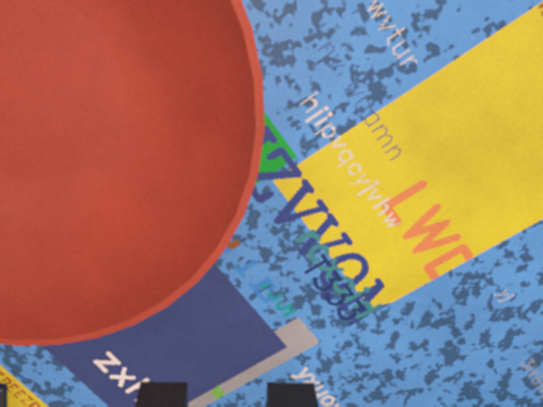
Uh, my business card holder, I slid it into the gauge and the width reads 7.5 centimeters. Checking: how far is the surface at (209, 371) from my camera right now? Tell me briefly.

The surface at (209, 371) has a depth from the camera of 28.3 centimeters.

